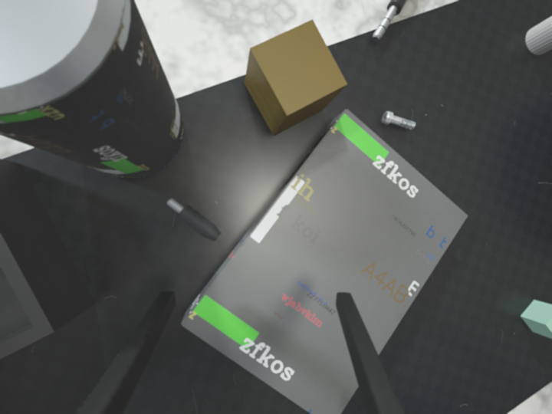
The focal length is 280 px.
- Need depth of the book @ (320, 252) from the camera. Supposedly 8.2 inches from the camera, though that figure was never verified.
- 7.1 inches
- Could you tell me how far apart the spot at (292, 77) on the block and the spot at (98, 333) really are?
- 7.7 inches
